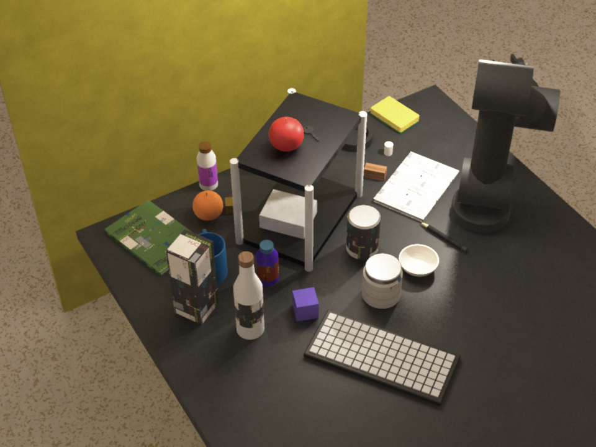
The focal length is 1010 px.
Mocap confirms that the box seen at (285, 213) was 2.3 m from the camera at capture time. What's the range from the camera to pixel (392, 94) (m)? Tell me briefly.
Relative to the camera, pixel (392, 94) sits at a depth of 3.73 m.
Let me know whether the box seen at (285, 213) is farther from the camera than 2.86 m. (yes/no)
No.
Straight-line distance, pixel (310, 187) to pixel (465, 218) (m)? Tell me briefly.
A string stretched from pixel (310, 187) to pixel (465, 218) would measure 0.44 m.
